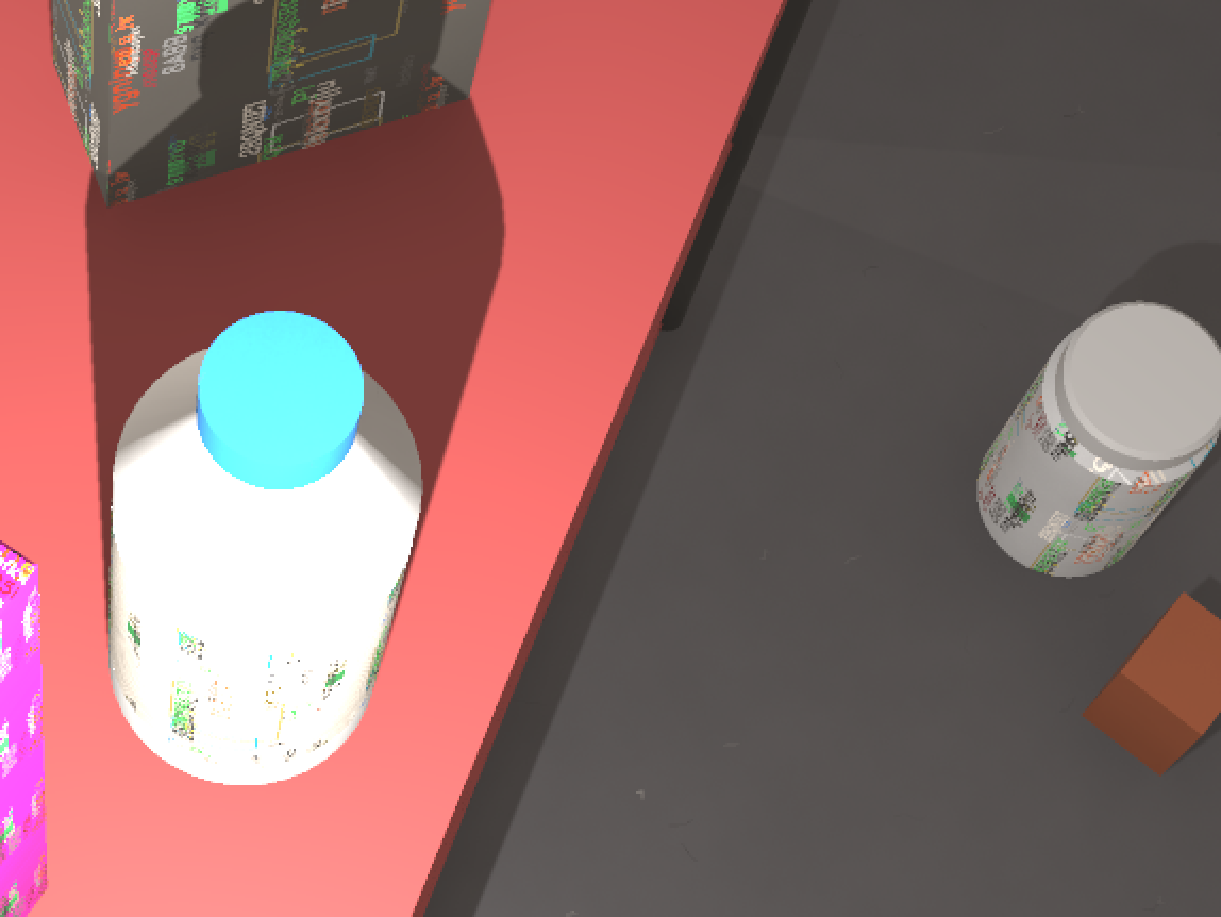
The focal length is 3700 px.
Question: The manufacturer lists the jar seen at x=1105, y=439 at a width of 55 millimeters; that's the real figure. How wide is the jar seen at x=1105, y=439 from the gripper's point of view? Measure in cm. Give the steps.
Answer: Real span ≈ 5.5 cm (from the question)
Answer: 5.5 cm
